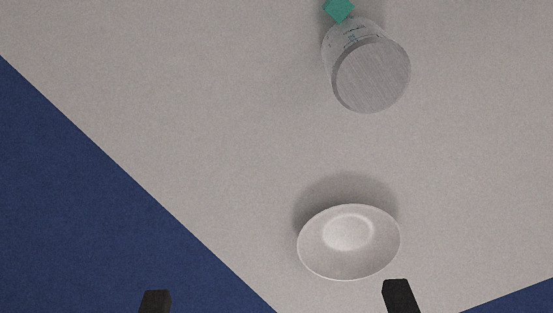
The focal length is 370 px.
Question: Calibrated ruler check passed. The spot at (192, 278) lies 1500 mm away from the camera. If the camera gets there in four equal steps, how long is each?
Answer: 375 mm

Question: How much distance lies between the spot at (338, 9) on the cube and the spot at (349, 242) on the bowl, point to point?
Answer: approx. 293 mm

